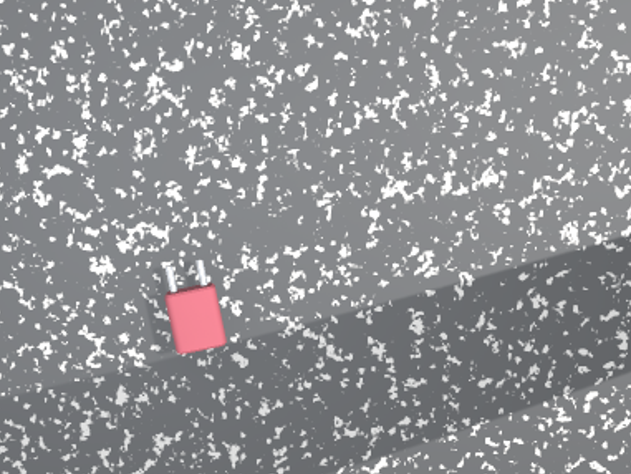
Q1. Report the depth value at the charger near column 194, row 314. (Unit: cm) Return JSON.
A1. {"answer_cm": 39}

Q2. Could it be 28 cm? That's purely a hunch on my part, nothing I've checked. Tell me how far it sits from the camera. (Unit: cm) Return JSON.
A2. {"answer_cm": 39}

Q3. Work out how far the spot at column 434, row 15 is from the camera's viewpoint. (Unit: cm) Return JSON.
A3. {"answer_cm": 42}

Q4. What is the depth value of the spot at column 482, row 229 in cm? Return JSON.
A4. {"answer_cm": 43}

